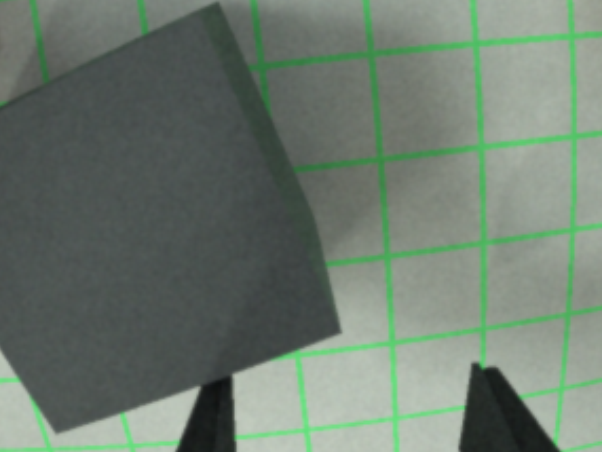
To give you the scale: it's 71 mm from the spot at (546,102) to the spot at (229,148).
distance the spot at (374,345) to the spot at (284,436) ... 29 mm
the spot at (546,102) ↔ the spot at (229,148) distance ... 71 mm
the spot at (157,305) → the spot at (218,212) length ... 15 mm
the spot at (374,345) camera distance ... 138 mm
